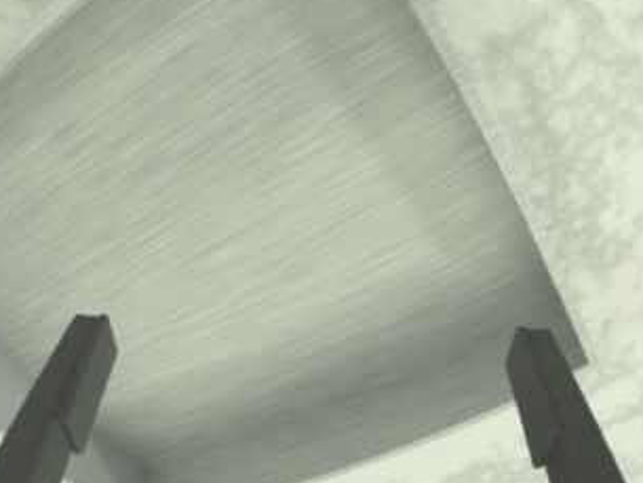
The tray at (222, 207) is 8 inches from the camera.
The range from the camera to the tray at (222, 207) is 8 inches.
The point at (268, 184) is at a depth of 8 inches.
